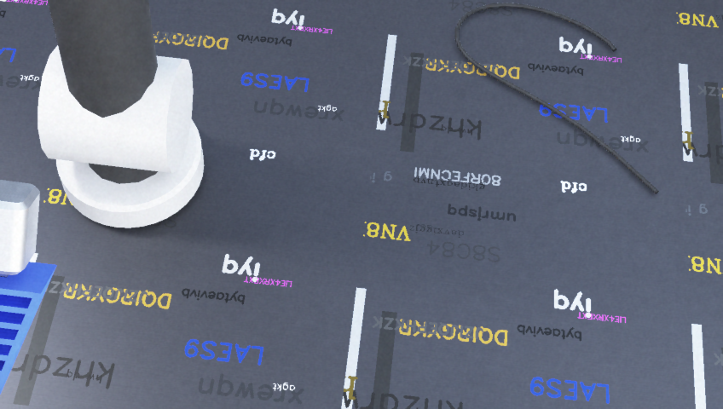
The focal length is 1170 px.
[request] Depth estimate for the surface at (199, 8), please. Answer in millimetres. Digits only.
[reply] 1218
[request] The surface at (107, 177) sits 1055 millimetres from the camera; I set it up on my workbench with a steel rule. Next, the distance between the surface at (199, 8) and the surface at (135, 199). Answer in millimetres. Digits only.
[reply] 265
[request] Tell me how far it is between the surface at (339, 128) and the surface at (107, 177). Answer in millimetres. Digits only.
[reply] 231
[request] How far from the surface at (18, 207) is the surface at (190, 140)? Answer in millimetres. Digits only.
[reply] 533
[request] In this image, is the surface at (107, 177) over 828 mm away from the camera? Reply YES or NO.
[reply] YES
